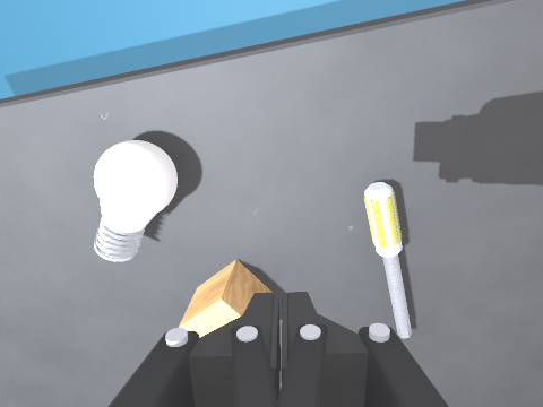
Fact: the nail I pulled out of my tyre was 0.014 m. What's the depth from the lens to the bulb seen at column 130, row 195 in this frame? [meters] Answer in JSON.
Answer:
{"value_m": 0.223}
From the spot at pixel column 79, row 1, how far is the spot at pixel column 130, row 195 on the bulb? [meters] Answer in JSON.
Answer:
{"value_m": 0.892}
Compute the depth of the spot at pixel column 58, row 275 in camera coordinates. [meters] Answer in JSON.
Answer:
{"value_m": 0.319}
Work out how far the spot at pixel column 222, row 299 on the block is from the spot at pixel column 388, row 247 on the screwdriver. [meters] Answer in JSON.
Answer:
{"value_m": 0.104}
